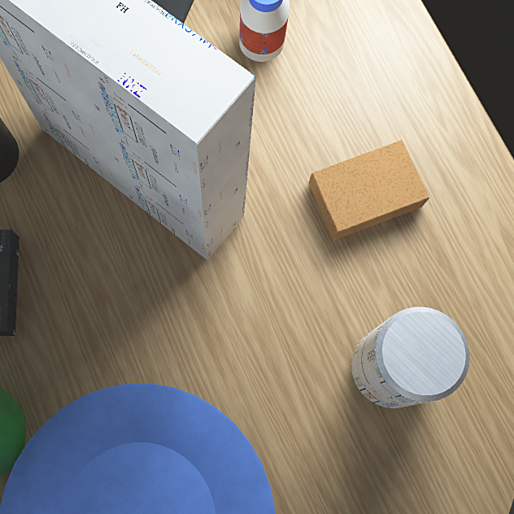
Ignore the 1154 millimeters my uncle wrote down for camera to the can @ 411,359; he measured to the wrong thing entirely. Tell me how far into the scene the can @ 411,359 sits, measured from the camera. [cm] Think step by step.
Actual size ≈ 6.4 cm
Edges: (401, 311), (418, 404)
Apparent size = √((418 - 401)² + (404 - 311)²) = 95 px
Focal length ≈ 820 px
Depth = focal length · actual size / apparent size = 820 · 6.4 / 95 = 55.2 cm
